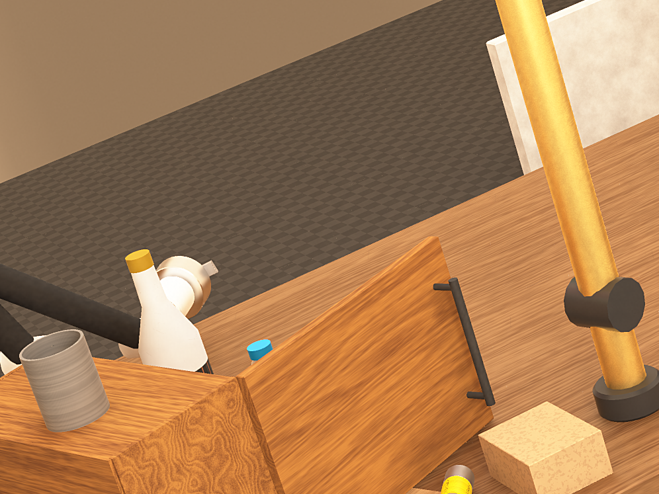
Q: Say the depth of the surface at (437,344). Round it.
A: Approx. 2.3 metres
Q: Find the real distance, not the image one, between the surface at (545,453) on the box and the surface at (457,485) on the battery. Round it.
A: Approx. 0.1 metres
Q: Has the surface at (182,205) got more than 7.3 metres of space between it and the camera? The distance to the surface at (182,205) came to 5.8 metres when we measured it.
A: No
